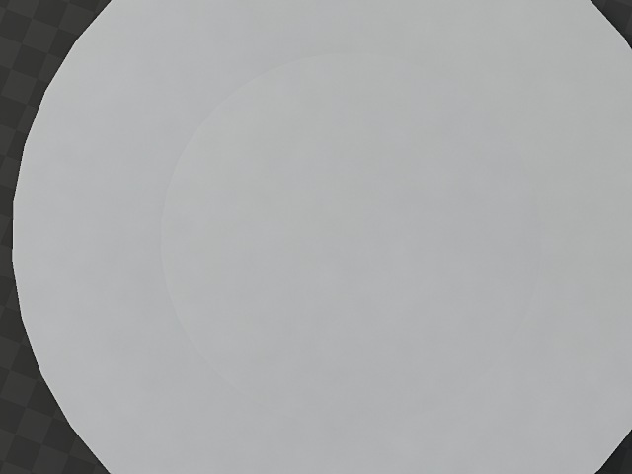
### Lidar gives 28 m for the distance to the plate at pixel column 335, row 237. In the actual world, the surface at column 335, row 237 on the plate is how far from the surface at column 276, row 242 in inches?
0.8 inches

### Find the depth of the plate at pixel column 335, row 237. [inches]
It looks closer to 27.6 inches, so I'd double-check that 28 m.

